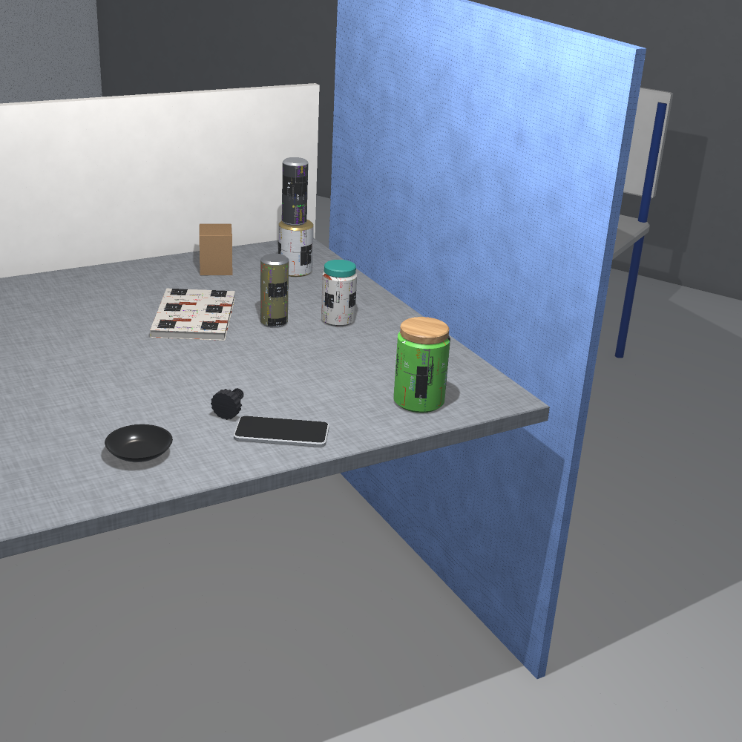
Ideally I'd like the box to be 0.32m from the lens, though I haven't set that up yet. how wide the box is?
I'd put it at 0.07m.
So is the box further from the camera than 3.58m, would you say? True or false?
False
